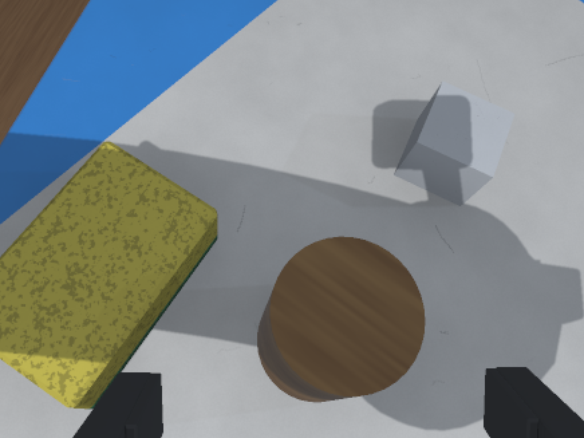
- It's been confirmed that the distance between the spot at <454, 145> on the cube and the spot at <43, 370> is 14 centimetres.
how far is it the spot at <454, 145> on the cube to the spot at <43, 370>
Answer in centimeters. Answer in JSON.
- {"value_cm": 14}
